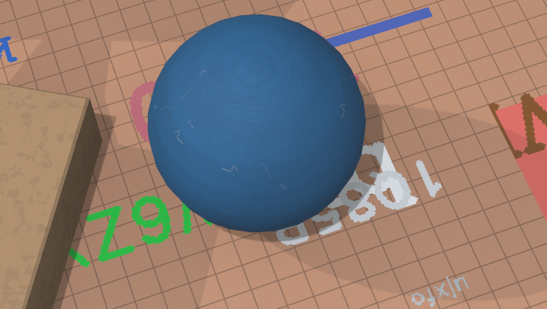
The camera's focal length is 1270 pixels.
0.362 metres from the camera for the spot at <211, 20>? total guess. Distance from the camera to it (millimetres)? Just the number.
407
